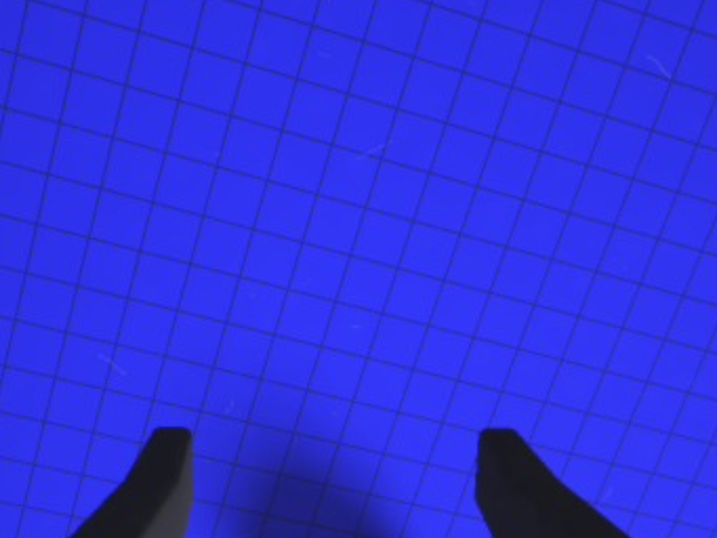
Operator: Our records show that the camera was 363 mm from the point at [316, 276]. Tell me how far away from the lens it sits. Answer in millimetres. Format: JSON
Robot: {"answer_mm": 363}
